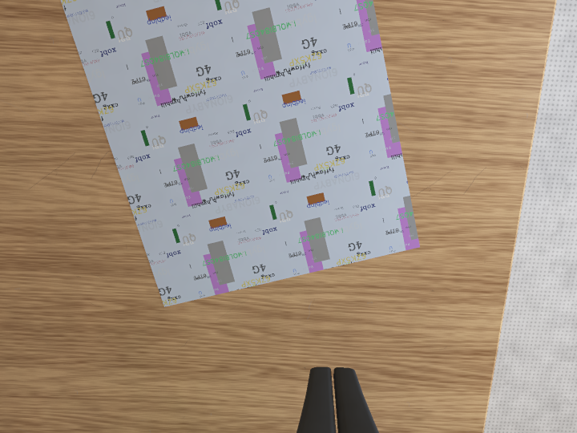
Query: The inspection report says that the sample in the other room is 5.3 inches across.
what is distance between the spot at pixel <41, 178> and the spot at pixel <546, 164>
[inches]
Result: 45.5 inches
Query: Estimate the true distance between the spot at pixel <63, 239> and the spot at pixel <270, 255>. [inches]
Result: 6.4 inches
